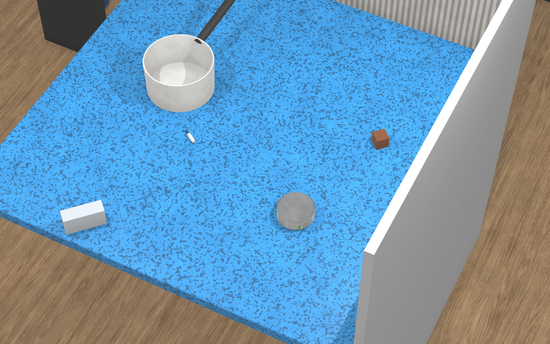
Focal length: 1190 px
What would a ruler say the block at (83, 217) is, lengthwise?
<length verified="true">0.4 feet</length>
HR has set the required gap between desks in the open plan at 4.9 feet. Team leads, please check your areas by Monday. 0.4 feet.
